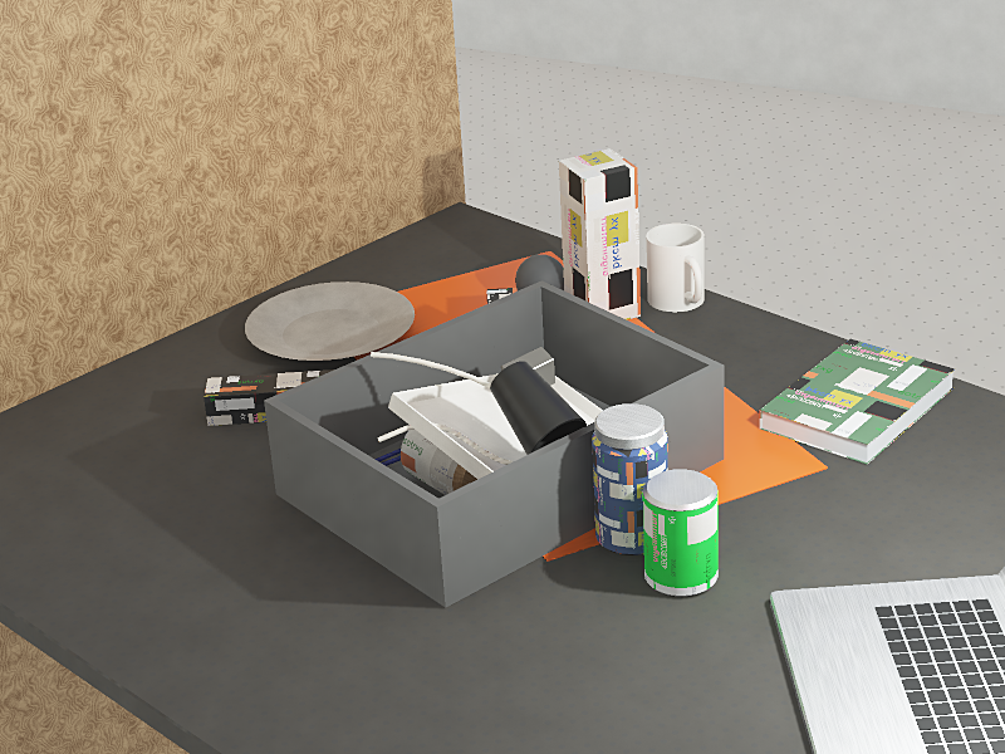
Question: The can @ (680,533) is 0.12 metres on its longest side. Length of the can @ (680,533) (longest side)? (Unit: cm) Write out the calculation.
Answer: Actual span = 12.0 cm (as stated)
No estimate is needed, so the answer is 12.0 cm.
